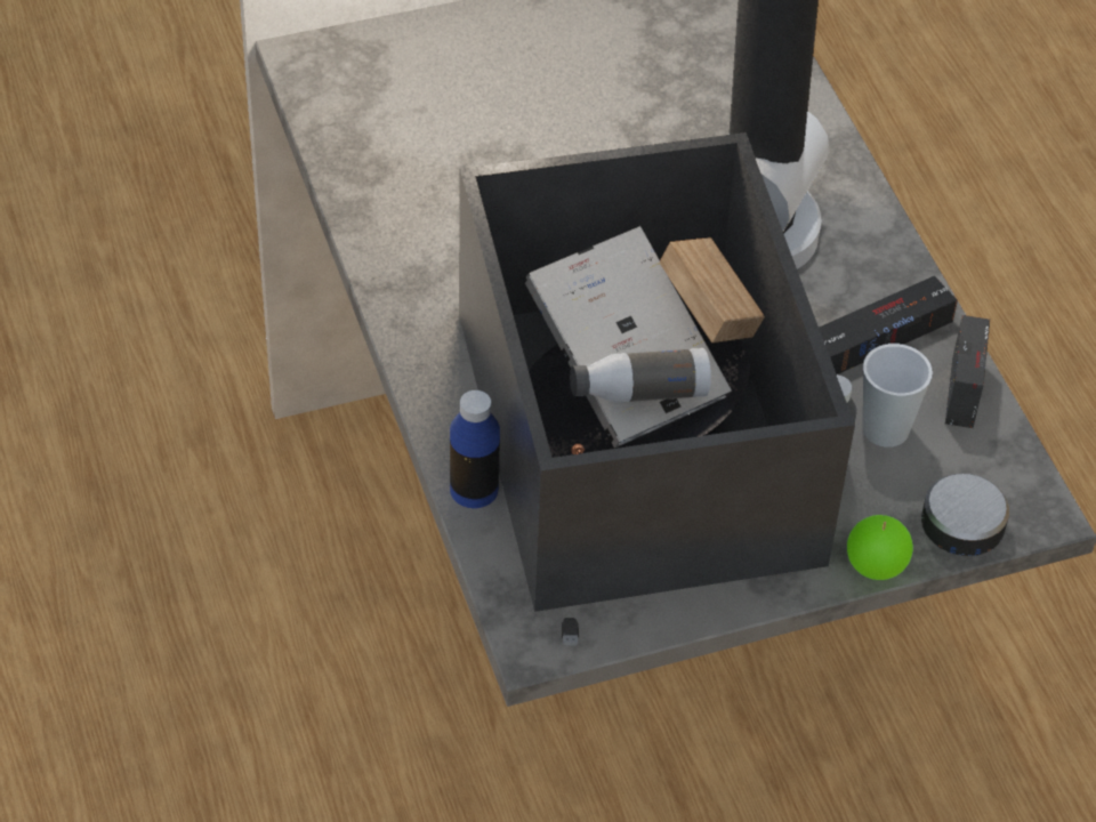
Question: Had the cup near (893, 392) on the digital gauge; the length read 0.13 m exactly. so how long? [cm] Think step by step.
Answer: Physical size = 13.0 cm, as given
No estimate is needed, so the answer is 13.0 cm.
